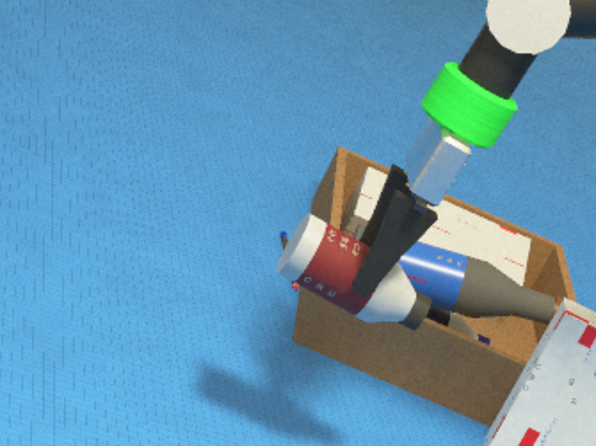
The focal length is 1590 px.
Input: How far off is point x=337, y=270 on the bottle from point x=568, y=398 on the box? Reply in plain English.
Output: About 0.34 metres, straight-line.
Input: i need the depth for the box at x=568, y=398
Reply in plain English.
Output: About 1.48 metres.
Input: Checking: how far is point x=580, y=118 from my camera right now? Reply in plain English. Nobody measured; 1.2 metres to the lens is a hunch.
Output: Looks like 2.88 metres.
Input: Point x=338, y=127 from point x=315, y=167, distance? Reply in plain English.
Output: Around 0.2 metres, point to point.
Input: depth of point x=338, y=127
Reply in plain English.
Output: Maybe 2.22 metres.
